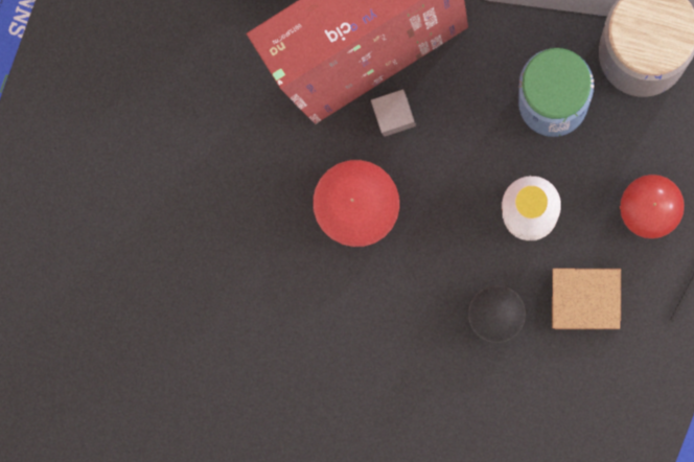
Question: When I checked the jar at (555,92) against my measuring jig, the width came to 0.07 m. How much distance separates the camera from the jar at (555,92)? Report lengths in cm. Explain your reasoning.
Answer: Physical size ≈ 7.0 cm (from the question)
Edge pixels: (519, 83), (589, 101)
Size in pixels = √((589 − 519)² + (101 − 83)²) = 72 px
Focal length ≈ 1750 px
Depth = focal length × physical size ÷ size in pixels = 1750 × 7.0 ÷ 72 = 170.1 cm
